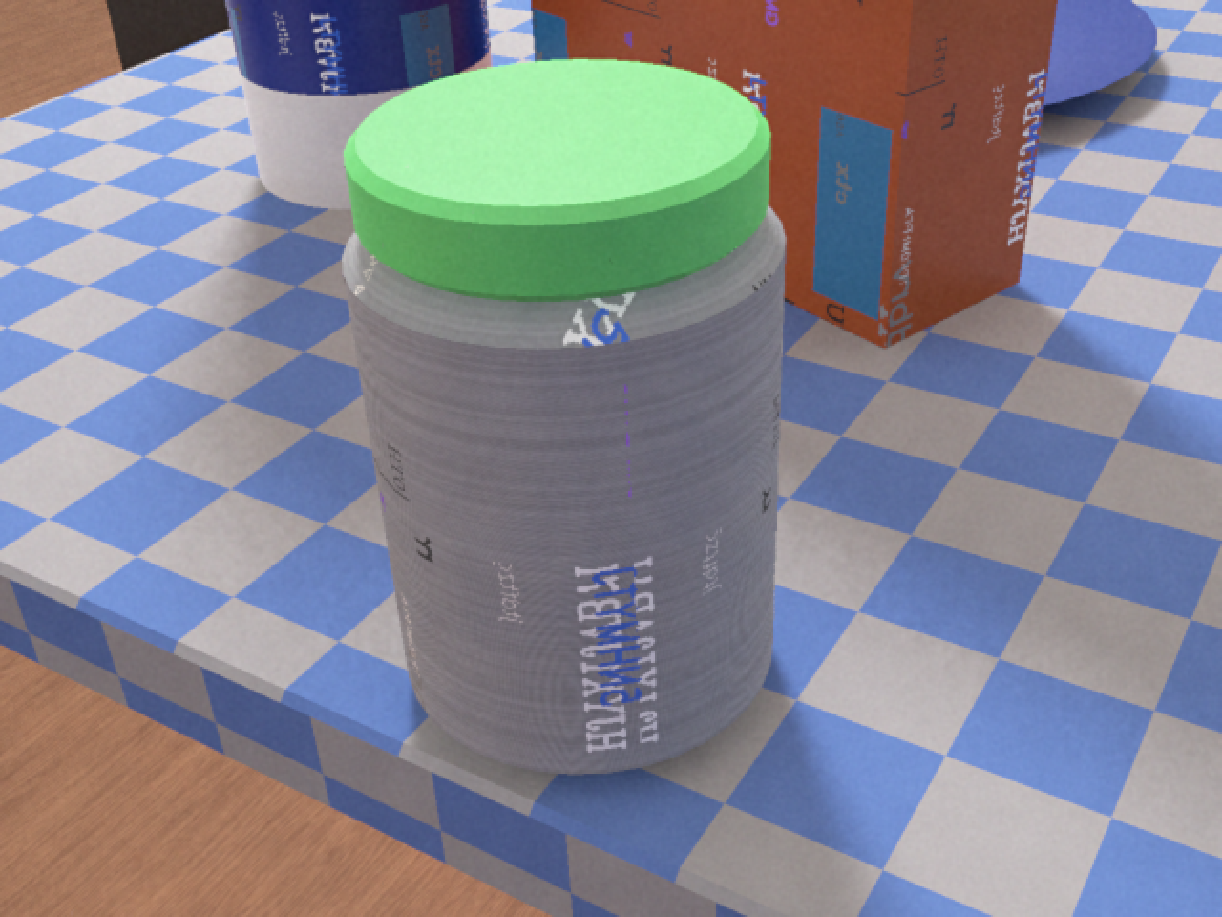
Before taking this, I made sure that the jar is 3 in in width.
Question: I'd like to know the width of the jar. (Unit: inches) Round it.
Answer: 3

